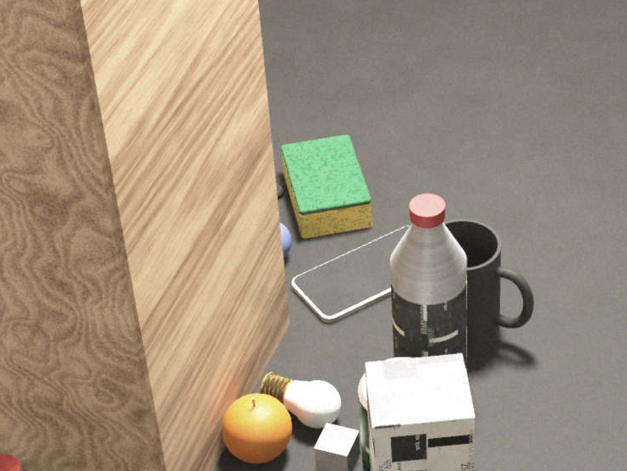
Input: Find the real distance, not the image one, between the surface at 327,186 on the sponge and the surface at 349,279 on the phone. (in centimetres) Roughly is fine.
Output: 12
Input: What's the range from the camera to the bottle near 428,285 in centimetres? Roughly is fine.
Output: 138
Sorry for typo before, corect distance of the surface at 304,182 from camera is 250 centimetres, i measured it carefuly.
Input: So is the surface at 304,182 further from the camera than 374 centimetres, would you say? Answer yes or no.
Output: no
